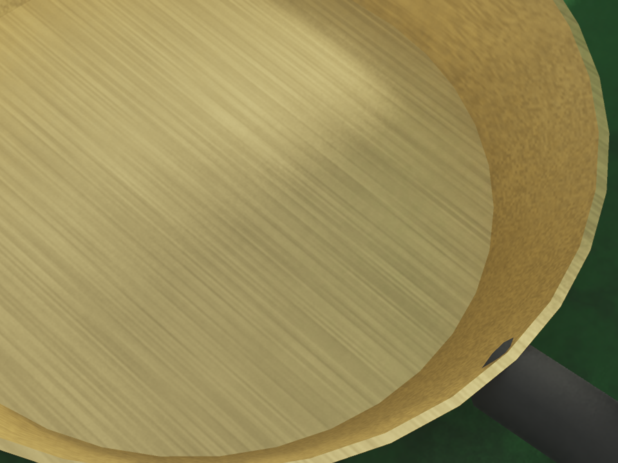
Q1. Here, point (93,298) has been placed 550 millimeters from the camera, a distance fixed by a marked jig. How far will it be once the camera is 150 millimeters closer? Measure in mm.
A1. It works out to 400 millimeters.

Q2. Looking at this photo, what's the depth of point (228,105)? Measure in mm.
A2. That's 602 millimeters.

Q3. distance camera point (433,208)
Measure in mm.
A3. That's 580 millimeters.

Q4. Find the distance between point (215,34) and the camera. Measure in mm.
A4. Depth: 622 millimeters.

